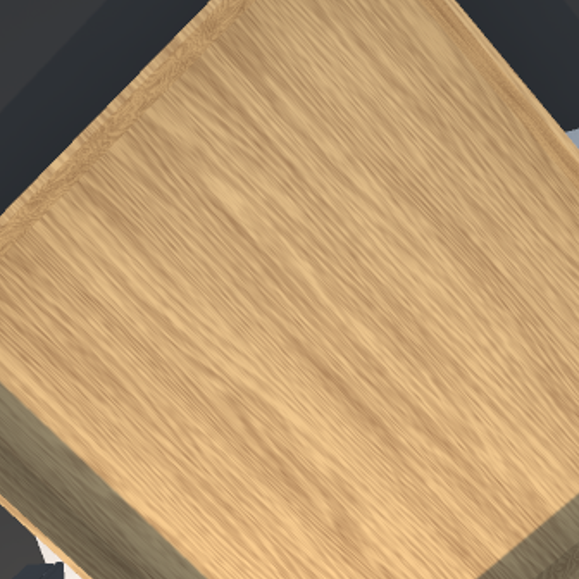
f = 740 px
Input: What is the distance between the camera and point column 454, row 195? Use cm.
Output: 34.8 cm
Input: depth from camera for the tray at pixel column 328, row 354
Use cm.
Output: 36 cm
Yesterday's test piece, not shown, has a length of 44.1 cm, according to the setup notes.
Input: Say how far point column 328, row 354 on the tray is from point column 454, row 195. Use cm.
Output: 9.6 cm
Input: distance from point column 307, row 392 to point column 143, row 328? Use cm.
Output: 8.5 cm
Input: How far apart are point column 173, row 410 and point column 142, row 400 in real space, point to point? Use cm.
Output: 1.6 cm
